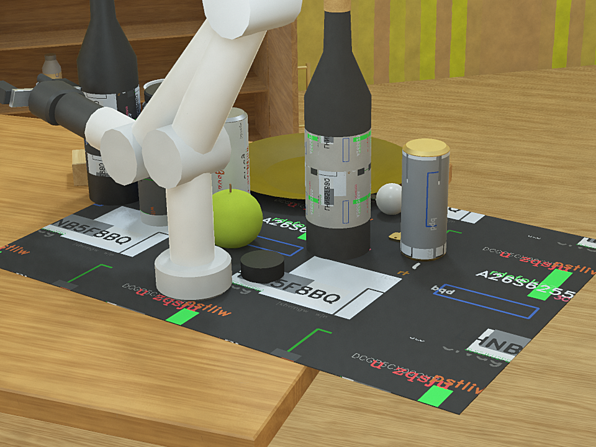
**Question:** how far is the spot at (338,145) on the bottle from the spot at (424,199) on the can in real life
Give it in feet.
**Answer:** 0.4 ft

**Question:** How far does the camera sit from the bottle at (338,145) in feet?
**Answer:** 4.2 ft

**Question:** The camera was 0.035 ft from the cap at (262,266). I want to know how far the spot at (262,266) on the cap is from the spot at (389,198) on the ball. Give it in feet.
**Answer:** 0.8 ft

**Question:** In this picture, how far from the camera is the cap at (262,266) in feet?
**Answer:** About 4.2 ft, going by the photo. Is 0.035 ft a typo?

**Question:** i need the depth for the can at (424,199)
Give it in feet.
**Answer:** 4.3 ft

